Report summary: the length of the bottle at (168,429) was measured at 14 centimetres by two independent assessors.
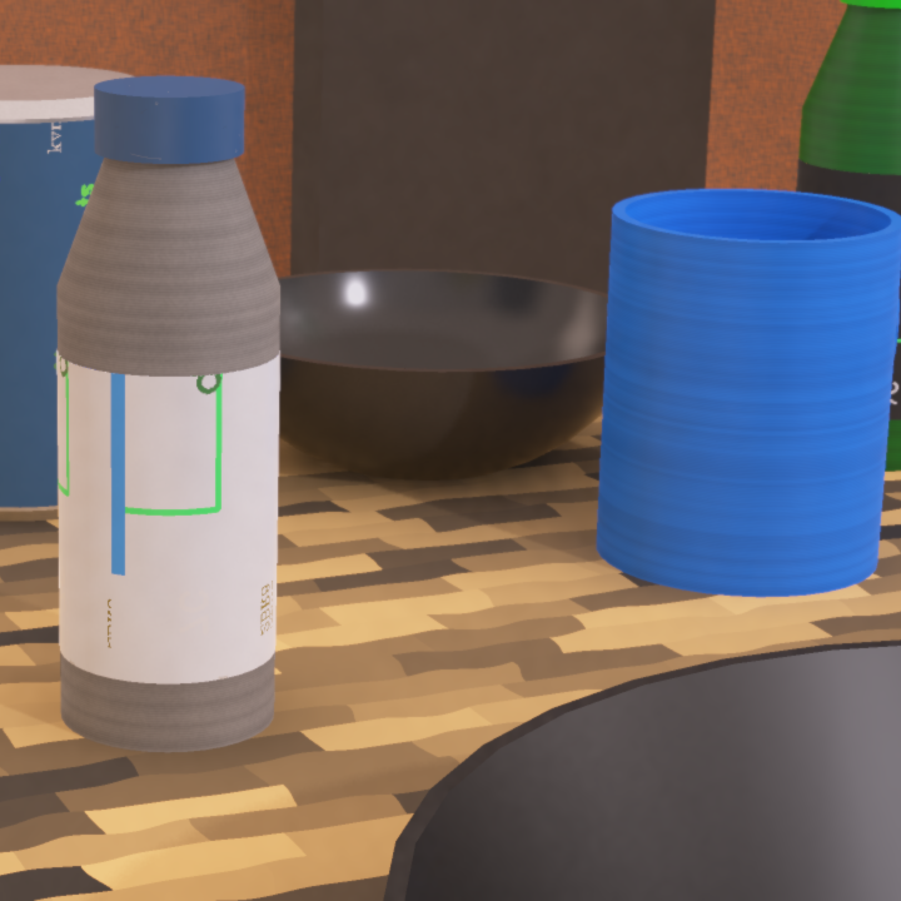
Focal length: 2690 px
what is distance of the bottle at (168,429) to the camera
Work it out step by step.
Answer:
Actual span ≈ 14.0 cm (as stated)
Endpoints: (168, 76), (168, 751)
Apparent span = 751 − 76 = 675 px
Depth = focal length × actual span / apparent span = 2690 × 14.0 / 675 = 55.8 cm
